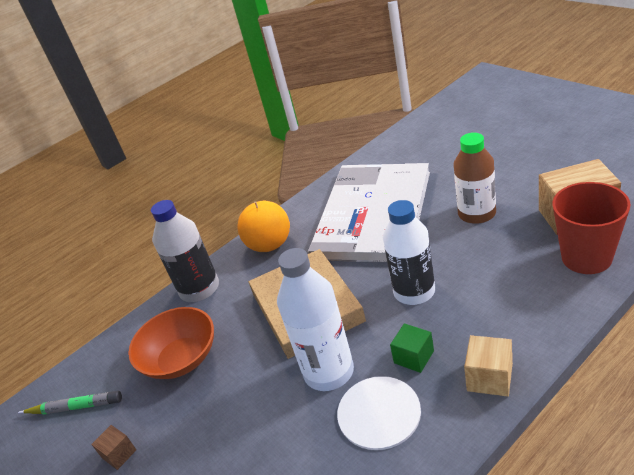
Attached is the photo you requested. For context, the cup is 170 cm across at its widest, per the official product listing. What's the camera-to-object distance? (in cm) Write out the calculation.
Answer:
170 cm can't be right, so I'll go by the picture.
Physical span ≈ 7.7 cm
Edge pixels: (554, 215), (620, 237)
Span in pixels = √((620 − 554)² + (237 − 215)²) = 70 px
Focal length ≈ 640 px
Distance from the camera = focal length × physical span / span in pixels = 640 × 7.7 / 70 = 70.4 cm
